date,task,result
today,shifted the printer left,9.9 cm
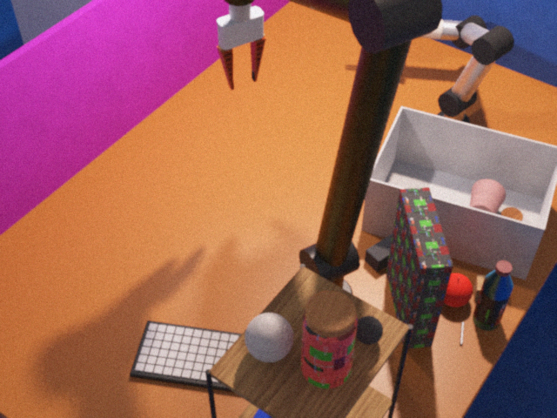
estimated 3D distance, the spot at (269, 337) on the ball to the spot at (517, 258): 84 cm
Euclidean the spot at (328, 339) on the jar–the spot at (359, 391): 13.1 cm
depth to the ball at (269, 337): 104.3 cm
